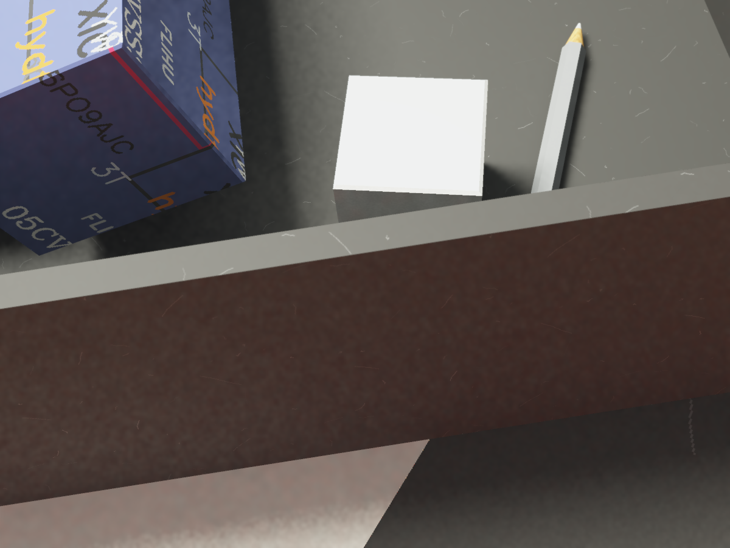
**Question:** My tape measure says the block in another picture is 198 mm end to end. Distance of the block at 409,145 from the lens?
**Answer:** ~315 mm.

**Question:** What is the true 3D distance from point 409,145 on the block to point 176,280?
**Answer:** ~123 mm.

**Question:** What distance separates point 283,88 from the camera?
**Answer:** ~391 mm.

